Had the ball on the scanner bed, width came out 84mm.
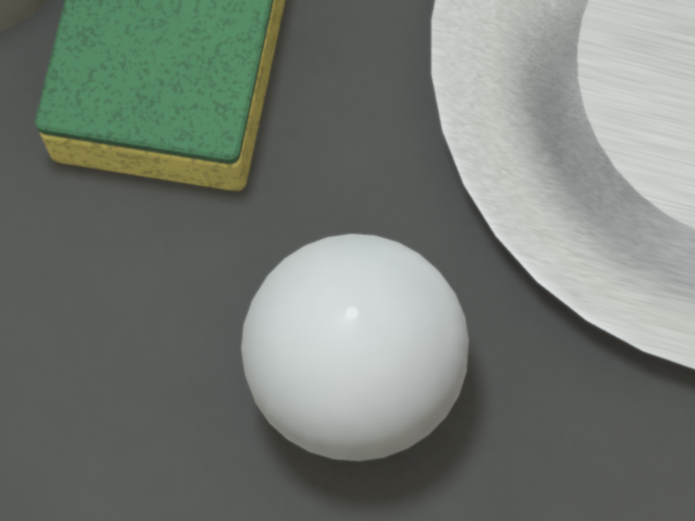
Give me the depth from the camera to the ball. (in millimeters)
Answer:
708mm
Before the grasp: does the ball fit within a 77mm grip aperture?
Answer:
no
